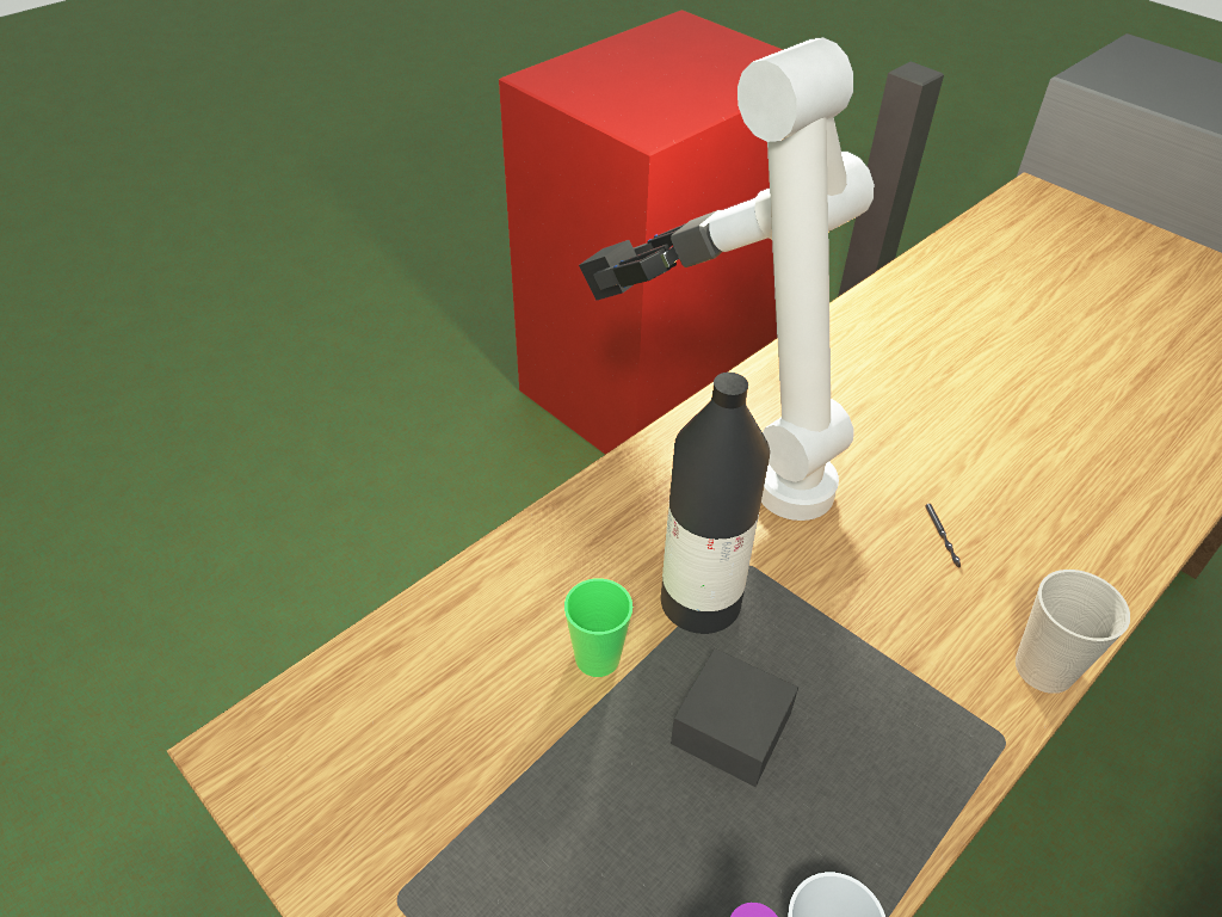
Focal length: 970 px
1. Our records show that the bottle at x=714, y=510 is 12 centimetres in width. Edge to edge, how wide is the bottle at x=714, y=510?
12 centimetres
